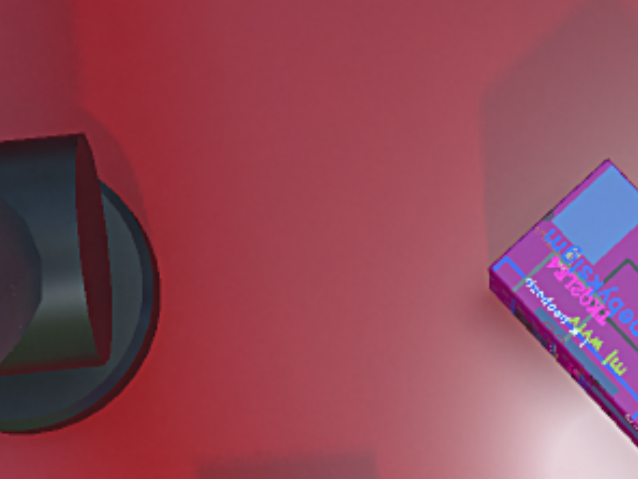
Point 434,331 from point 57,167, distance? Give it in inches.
9 inches
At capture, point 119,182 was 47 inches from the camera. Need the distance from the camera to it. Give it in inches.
47 inches
